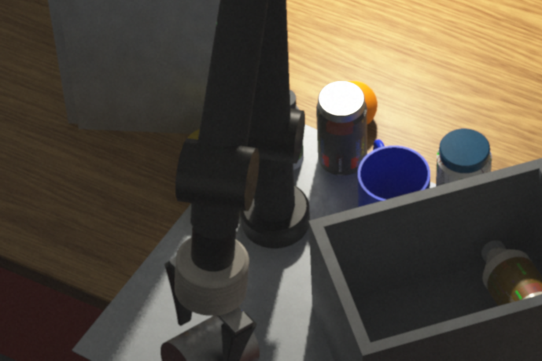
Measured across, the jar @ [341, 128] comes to 0.06 m.
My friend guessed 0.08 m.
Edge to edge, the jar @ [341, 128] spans 0.06 m.
